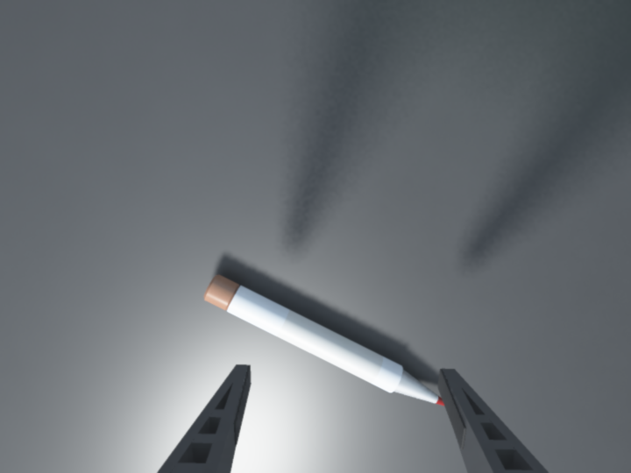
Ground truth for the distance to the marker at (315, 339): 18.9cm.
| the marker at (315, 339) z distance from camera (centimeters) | 18.9 |
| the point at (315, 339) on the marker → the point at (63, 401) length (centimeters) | 13 |
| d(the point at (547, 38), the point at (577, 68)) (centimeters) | 1.6 |
